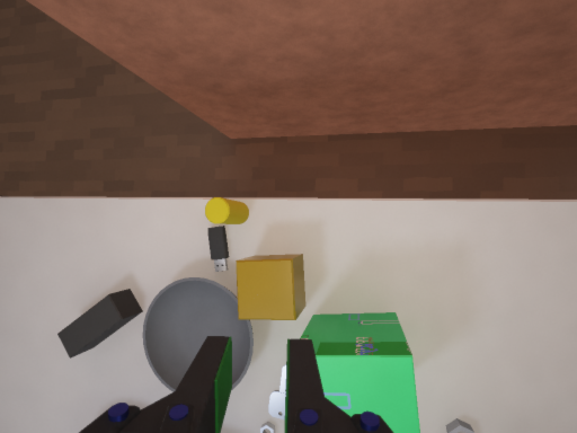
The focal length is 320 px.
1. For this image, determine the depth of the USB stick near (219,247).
Roughly 31.7 cm from the viewpoint.
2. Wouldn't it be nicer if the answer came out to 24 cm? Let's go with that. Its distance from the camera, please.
The USB stick near (219,247) sits about 31.7 cm away.
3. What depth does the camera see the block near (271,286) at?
The camera is 26.1 cm from the block near (271,286).
